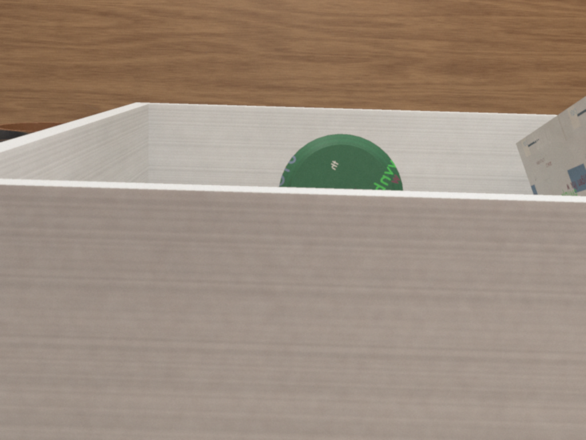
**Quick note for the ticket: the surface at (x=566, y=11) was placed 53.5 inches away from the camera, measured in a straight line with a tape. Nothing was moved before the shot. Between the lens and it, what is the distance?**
53.5 inches

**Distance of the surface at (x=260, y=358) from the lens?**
13.6 inches

